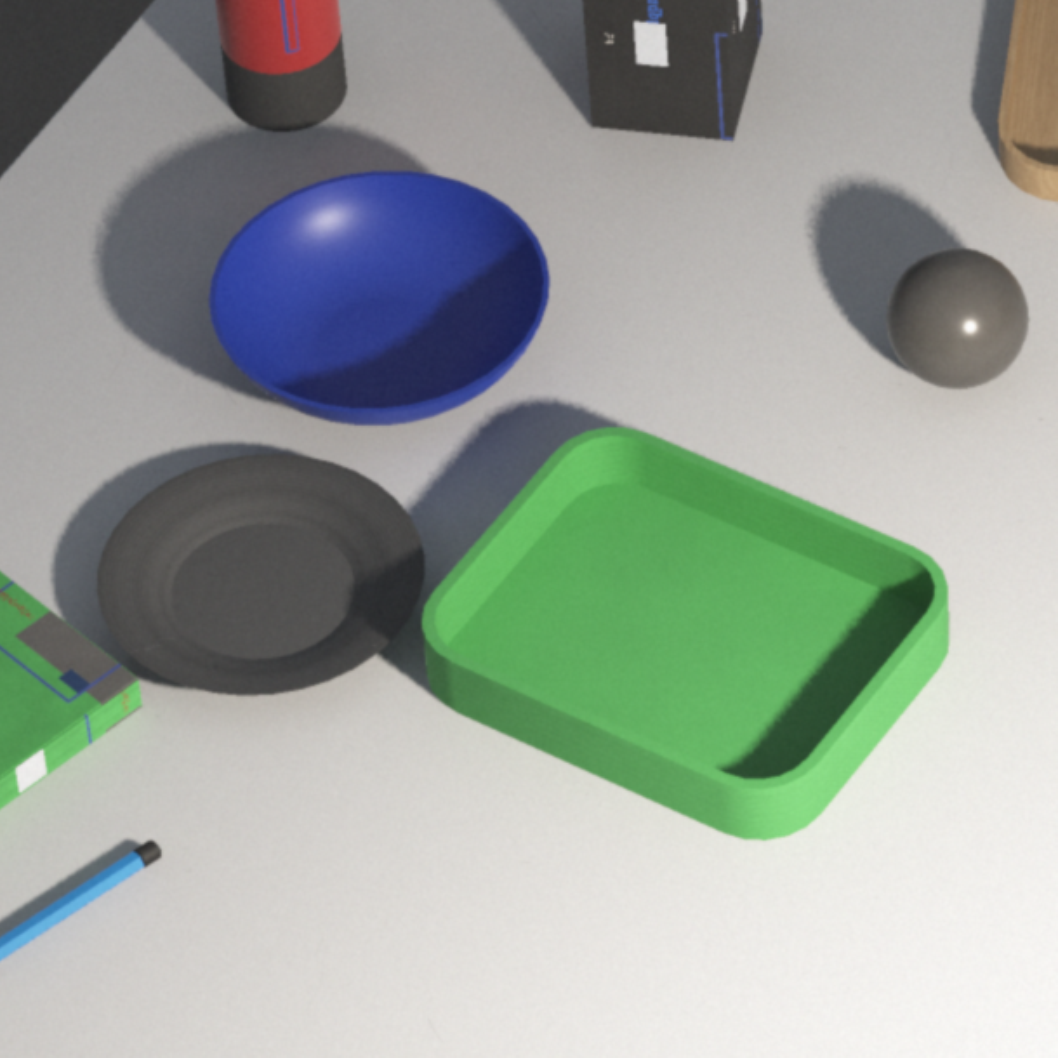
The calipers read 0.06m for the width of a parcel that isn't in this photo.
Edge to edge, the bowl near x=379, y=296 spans 0.16m.
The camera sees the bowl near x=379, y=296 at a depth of 3.97m.
